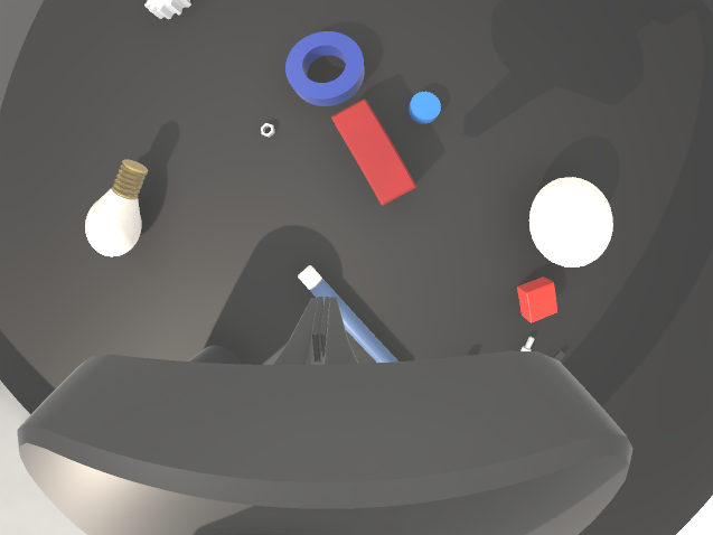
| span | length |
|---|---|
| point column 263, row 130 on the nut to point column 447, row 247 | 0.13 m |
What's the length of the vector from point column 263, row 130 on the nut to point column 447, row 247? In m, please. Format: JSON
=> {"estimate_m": 0.13}
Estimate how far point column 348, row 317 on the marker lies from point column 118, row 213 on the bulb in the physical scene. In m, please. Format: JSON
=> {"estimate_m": 0.16}
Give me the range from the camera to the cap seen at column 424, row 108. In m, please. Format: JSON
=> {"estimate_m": 0.16}
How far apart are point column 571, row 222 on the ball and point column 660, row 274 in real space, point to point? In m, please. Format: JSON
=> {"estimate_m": 0.15}
